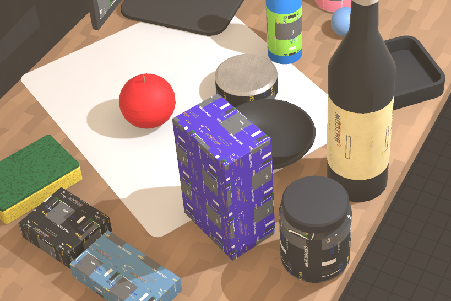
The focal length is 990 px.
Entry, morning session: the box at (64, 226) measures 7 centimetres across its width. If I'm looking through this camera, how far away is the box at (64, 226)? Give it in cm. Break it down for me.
Real size ≈ 7.0 cm, as given
Edge pixels: (40, 249), (89, 205)
Size in the image = √((89 − 40)² + (249 − 205)²) = 66 px
Distance from the camera = focal length × real size ÷ size in the image = 990 × 7.0 ÷ 66 = 105.0 cm
